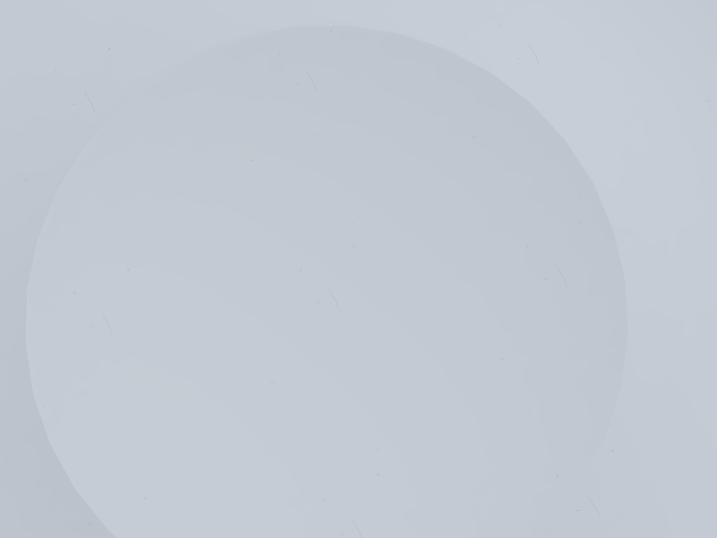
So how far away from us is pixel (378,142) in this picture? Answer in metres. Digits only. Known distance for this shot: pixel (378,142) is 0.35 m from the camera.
0.35

